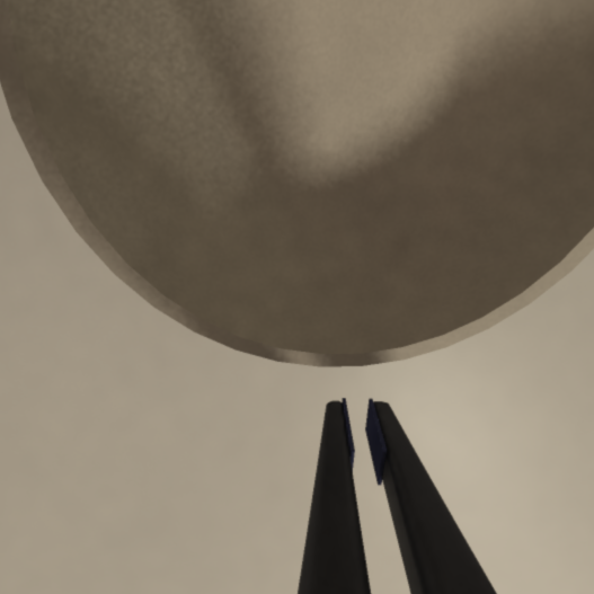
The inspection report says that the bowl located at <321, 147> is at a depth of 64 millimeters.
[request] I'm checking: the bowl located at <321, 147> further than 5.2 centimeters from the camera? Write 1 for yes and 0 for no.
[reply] 1
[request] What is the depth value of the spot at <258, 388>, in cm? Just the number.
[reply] 9.4
